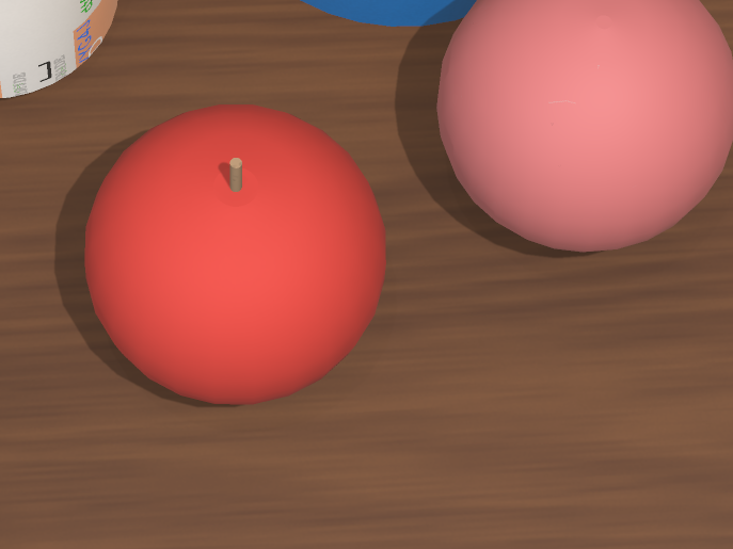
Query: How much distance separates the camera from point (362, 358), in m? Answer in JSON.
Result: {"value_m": 0.681}
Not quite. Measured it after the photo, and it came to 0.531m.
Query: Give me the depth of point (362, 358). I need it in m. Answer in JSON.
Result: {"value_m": 0.531}
